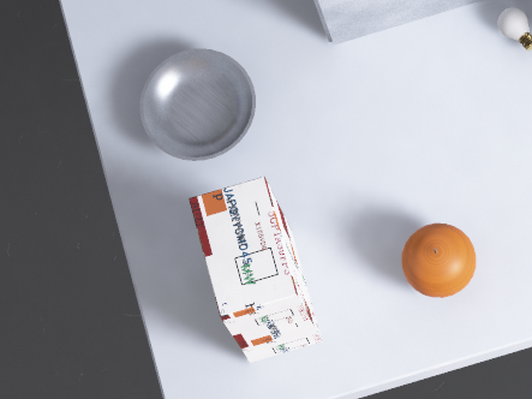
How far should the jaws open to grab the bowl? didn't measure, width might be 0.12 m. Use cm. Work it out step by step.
Depth ≈ 251.4 cm
Edge pixels: (156, 146), (238, 64)
Size in pixels = √((238 - 156)² + (146 - 64)²) = 116 px
Focal length ≈ 2980 px
Physical size = depth · size in pixels / focal length = 251.4 · 116 / 2980 = 9.8 cm
